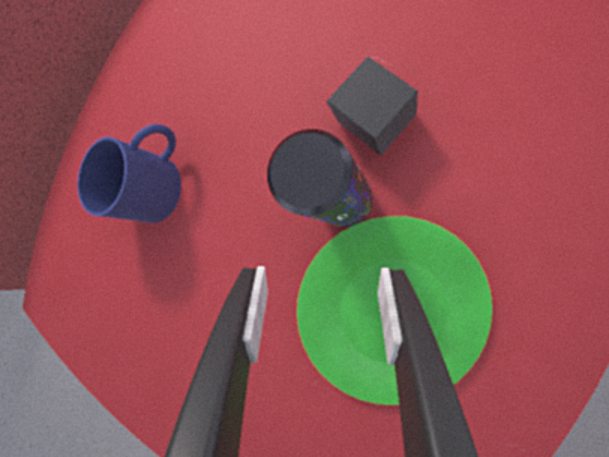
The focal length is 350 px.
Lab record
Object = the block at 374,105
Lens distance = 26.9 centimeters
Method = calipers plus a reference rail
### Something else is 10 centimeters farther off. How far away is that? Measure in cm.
36.9 centimeters

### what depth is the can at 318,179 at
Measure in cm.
19.8 centimeters

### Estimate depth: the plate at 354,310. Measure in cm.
31.8 centimeters

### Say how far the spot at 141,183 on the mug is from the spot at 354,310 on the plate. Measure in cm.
23.9 centimeters

